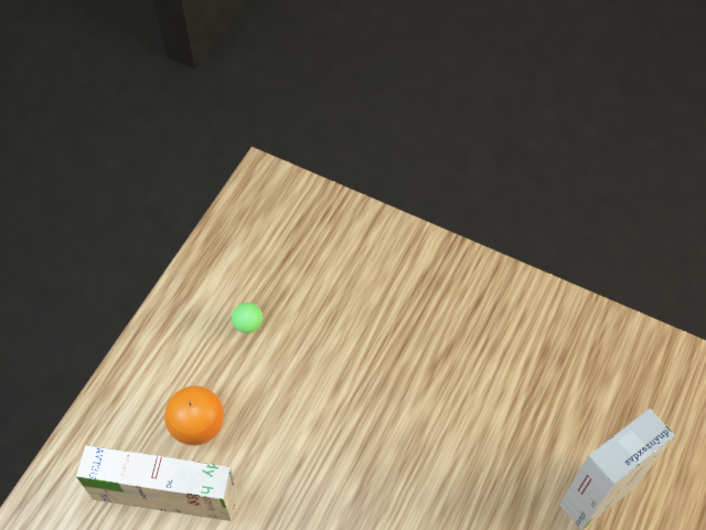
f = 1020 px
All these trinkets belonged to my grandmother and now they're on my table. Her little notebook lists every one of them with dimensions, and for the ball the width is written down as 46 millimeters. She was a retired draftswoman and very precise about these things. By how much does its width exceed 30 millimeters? 16 millimeters
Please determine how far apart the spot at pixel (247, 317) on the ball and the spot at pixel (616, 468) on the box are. 601 millimeters
